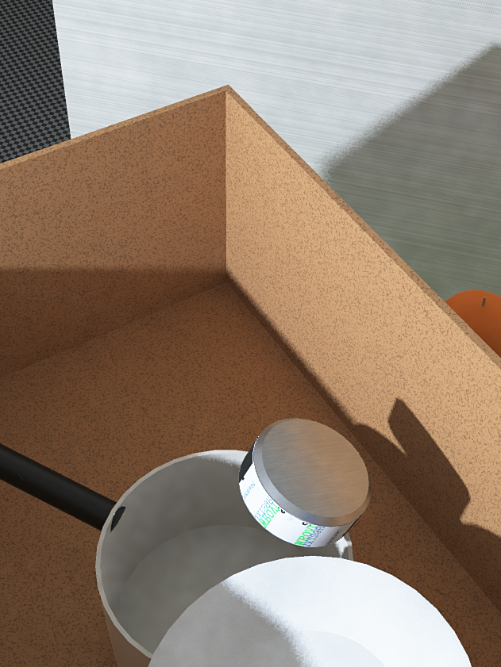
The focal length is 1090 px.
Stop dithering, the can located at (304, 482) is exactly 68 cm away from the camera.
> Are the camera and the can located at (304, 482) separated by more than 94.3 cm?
No.
